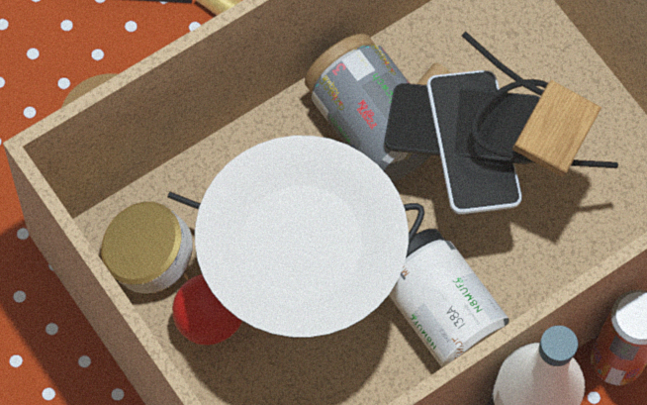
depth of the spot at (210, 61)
approx. 6.3 feet

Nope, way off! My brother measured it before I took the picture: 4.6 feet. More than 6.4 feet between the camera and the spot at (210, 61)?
no

